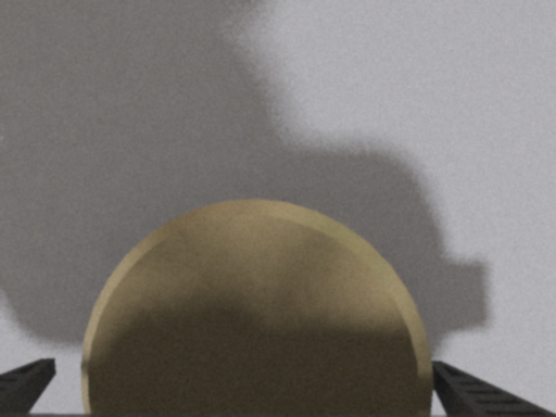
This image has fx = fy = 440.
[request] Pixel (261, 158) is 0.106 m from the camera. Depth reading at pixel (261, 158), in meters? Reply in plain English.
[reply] The stated value is 0.106 meters.
